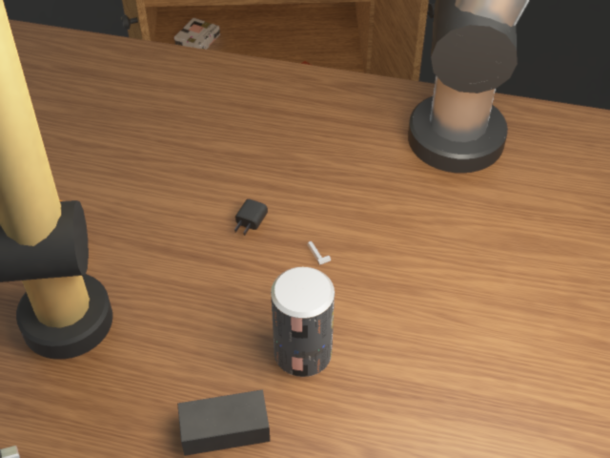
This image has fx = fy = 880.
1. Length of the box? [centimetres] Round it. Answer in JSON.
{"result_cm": 9}
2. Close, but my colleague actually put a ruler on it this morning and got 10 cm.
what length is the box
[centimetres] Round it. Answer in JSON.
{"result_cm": 10}
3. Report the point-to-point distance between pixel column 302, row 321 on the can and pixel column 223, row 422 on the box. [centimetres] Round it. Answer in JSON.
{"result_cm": 15}
